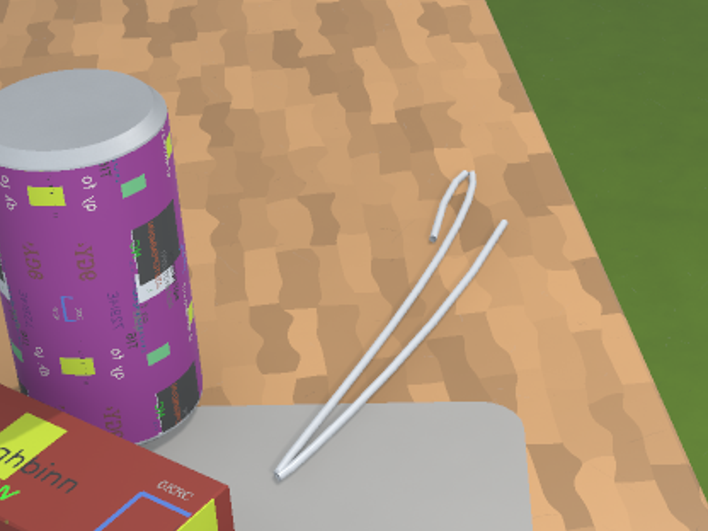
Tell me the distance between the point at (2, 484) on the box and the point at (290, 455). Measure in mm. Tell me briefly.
Looks like 105 mm.
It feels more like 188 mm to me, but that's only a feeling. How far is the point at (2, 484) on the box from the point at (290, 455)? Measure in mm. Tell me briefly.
About 105 mm, straight-line.
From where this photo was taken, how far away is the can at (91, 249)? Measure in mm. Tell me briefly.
522 mm or so.
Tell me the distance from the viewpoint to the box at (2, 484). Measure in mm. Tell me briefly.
Close to 504 mm.
